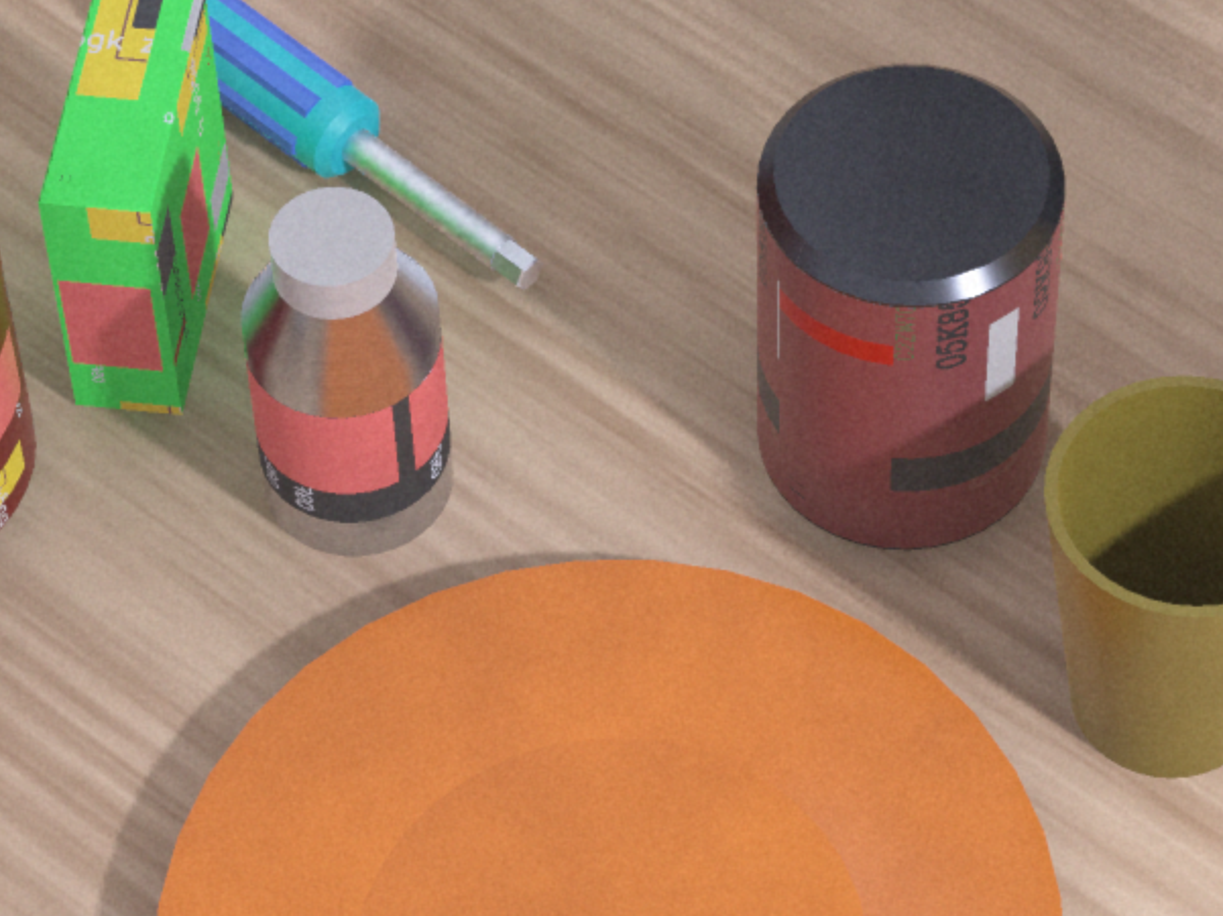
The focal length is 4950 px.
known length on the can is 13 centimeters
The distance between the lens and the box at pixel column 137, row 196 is 125 centimeters.
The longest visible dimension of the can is 13 centimeters.
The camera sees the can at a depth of 121 centimeters.
